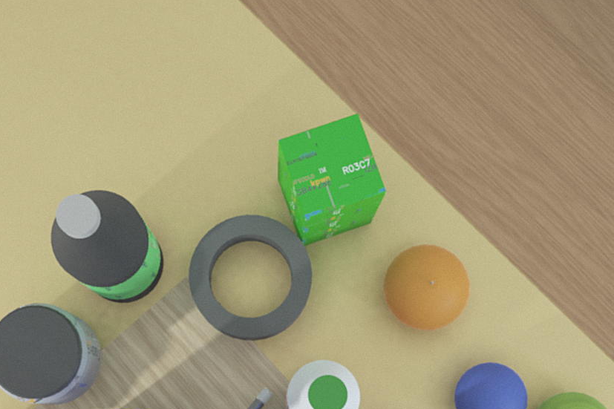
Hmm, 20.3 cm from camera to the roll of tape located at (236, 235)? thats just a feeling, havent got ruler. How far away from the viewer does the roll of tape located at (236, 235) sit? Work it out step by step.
Physical span ≈ 11.1 cm
Edge pixels: (188, 277), (311, 277)
Span in the image = 311 - 188 = 123 px
Focal length ≈ 1320 px
Depth = focal length * physical span / span in the image = 1320 * 11.1 / 123 = 119.1 cm
